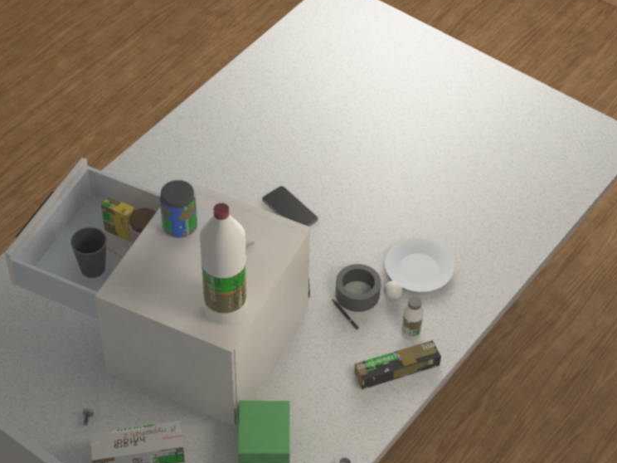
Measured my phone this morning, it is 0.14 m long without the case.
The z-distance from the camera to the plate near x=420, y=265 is 3.31 m.
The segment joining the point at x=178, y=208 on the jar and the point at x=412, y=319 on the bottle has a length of 0.59 m.
